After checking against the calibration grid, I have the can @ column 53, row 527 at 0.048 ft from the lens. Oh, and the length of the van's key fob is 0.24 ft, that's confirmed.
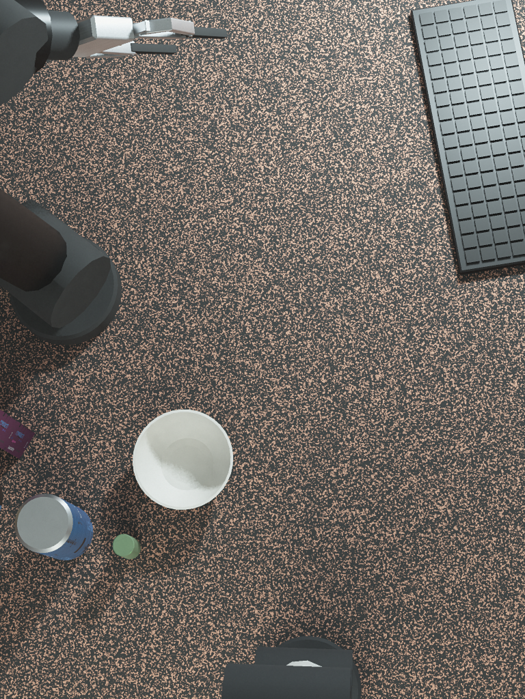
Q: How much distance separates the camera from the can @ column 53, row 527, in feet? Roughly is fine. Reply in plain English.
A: That 0.048 ft doesn't fit this picture. I'd estimate 5 ft.
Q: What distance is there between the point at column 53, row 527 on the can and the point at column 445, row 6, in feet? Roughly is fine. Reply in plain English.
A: Estimated: 3 ft.
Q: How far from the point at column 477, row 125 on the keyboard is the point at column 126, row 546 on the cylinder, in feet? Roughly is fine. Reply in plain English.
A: About 2 ft apart.
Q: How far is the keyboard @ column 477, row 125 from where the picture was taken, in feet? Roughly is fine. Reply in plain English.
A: Its depth is about 5 ft.
